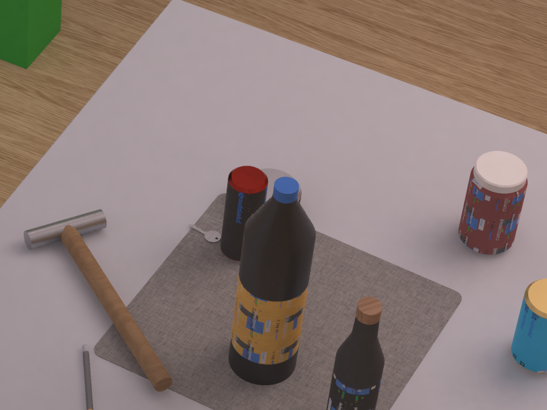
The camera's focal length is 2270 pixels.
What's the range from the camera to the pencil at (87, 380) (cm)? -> 287
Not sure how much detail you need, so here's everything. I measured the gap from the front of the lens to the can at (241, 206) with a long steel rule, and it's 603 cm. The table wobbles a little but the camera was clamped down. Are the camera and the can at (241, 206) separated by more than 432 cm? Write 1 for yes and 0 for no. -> 1
